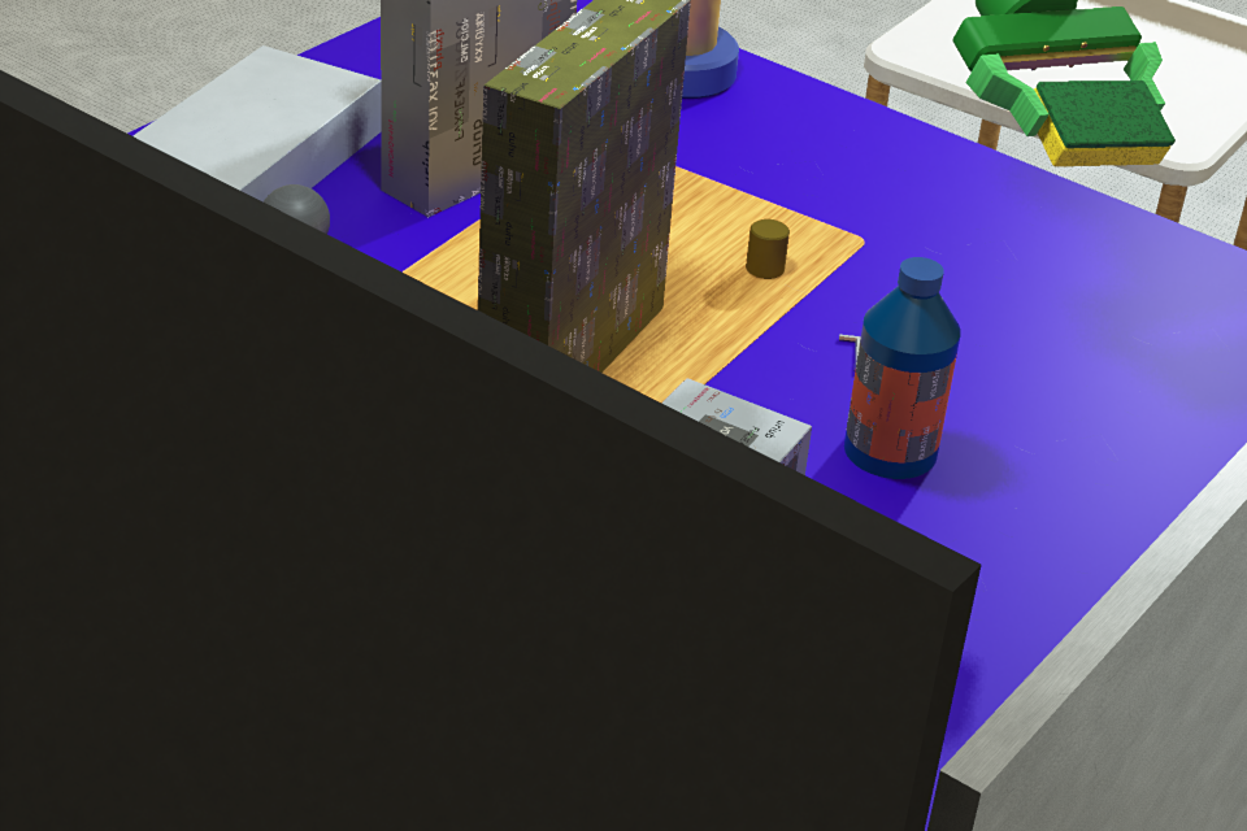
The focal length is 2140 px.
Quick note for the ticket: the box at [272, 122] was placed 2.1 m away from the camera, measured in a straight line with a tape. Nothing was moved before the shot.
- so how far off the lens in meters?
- 2.1 m
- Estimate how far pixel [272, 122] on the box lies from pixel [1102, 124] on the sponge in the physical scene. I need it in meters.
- Roughly 0.81 m
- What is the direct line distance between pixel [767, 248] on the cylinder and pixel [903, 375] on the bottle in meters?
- Roughly 0.32 m
